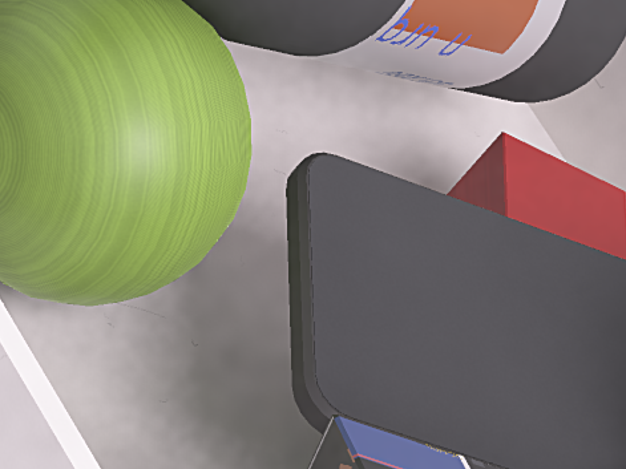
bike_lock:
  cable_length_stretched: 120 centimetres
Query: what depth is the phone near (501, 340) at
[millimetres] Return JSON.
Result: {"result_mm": 858}
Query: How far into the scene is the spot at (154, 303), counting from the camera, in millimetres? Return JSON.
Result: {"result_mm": 883}
